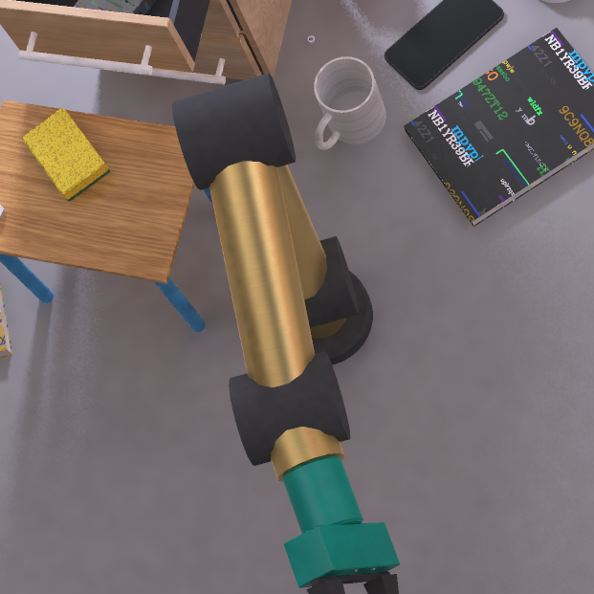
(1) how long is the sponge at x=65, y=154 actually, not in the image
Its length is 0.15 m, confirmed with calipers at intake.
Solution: The stated value is 0.15 m.
